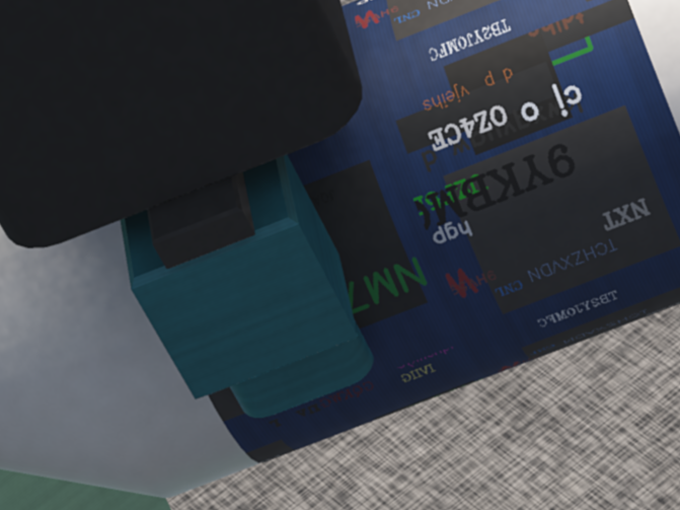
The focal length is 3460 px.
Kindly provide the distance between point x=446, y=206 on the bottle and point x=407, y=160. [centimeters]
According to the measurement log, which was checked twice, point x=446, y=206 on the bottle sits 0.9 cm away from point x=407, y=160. 0.9 cm.
